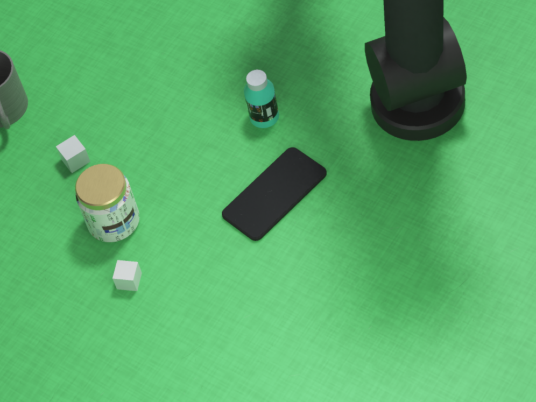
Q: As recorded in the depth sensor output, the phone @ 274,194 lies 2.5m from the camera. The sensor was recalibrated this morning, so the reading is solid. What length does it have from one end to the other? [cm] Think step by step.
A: Distance = 250.0 cm (your figure)
Edges: (237, 229), (310, 158)
Apparent size = sqrt((310 - 237)**2 + (229 - 158)**2) = 102 px
Focal length ~ 1530 px
Physical size = distance * apparent size / focal length = 250.0 * 102 / 1530 = 16.7 cm
